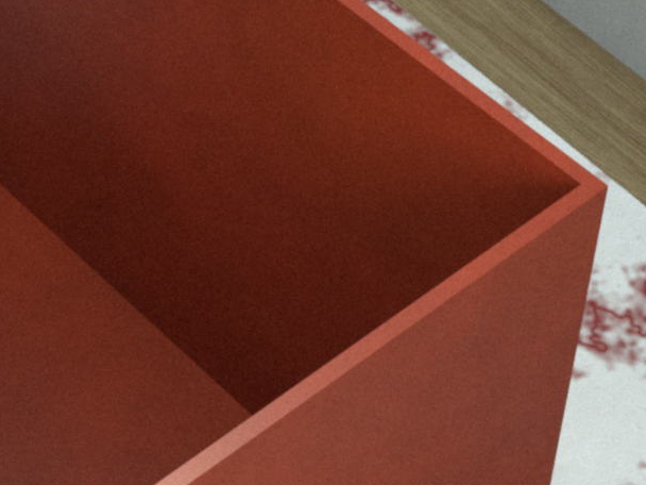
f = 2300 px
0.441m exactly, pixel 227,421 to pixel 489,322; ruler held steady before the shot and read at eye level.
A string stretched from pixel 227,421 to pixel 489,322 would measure 0.441m.
